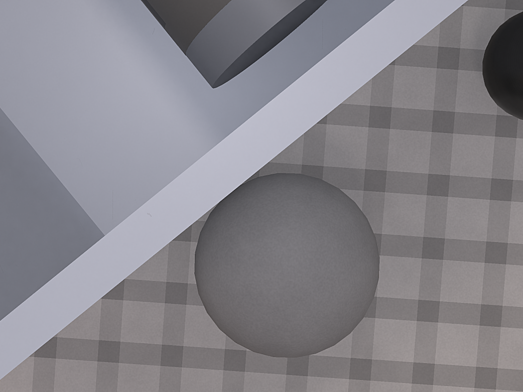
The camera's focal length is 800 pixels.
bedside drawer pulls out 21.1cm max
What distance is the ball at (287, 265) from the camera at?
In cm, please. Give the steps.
Real span ≈ 6.3 cm
Edge pixels: (204, 224), (369, 306)
Span in pixels = √((369 − 204)² + (306 − 224)²) = 184 px
Distance from the camera = focal length × real span / span in pixels = 800 × 6.3 / 184 = 27.4 cm
